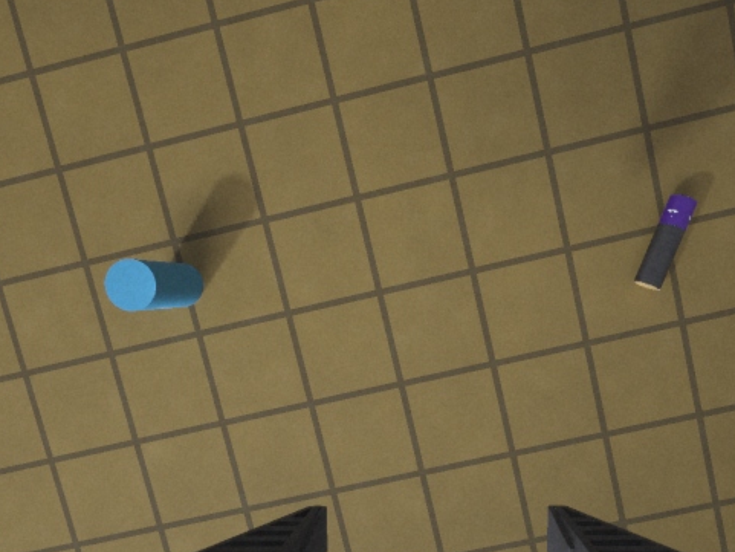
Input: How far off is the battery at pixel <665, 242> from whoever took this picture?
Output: 224 mm
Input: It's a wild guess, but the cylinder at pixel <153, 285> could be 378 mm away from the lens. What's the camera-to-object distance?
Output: 241 mm
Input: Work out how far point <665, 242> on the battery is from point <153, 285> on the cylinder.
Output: 262 mm
